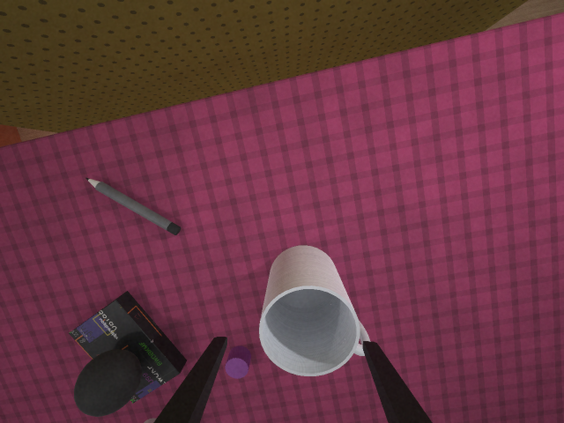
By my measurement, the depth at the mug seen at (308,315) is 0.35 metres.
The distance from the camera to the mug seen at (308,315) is 0.35 metres.
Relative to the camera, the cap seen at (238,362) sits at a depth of 0.366 metres.
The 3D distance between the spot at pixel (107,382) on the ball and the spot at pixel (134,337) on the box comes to 0.063 metres.
